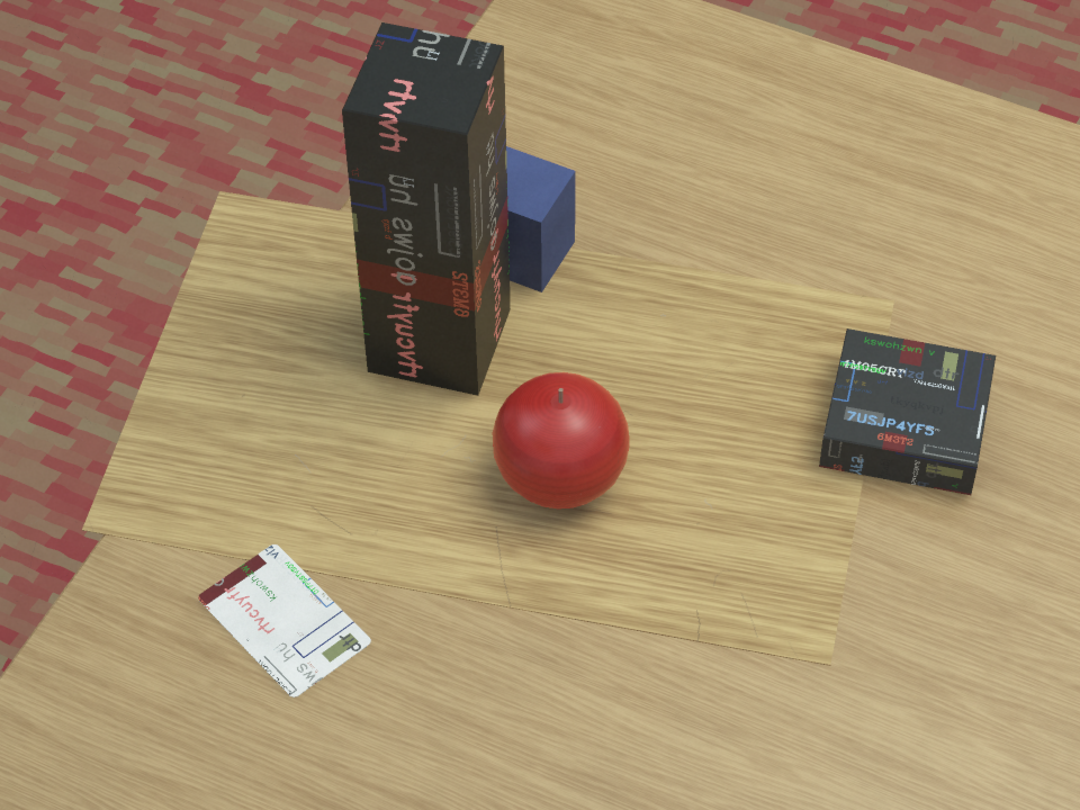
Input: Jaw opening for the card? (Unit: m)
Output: 0.05 m.
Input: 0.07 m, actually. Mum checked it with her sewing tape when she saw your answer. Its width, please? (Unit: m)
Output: 0.07 m.
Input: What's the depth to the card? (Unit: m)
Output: 1.75 m.
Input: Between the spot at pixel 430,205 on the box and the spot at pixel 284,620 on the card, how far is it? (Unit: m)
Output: 0.31 m.
